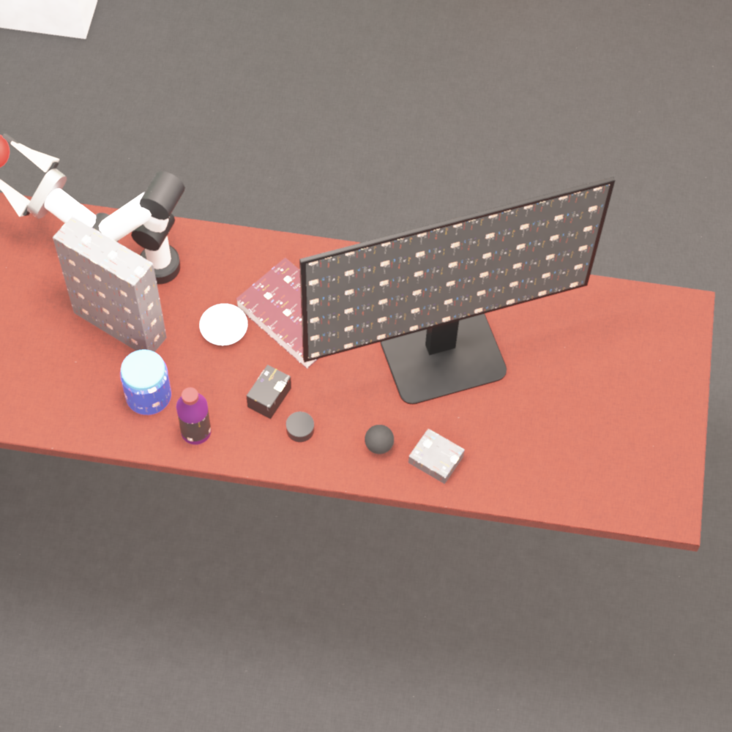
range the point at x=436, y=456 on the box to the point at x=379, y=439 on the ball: 0.11 metres
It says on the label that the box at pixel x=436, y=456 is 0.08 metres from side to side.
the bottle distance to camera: 2.82 metres
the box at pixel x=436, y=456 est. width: 0.08 metres
